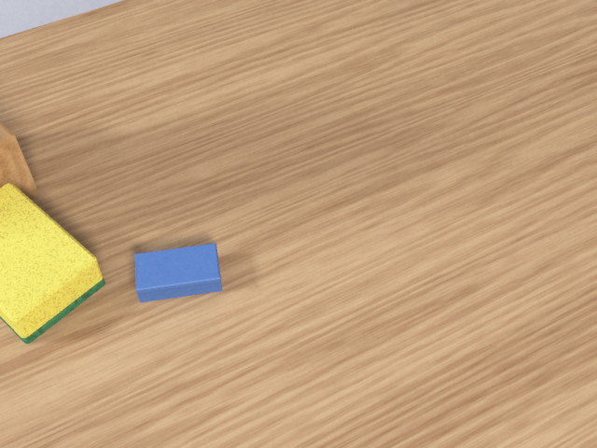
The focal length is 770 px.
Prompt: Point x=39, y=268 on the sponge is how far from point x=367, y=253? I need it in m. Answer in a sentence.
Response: The vector from point x=39, y=268 on the sponge to point x=367, y=253 has a length of 0.204 m.

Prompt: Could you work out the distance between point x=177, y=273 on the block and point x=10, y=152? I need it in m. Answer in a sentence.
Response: The distance from point x=177, y=273 on the block to point x=10, y=152 is 0.135 m.

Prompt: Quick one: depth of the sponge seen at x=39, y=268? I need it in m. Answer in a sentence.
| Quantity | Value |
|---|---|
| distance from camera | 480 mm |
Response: The z-distance from the camera to the sponge seen at x=39, y=268 is 0.48 m.

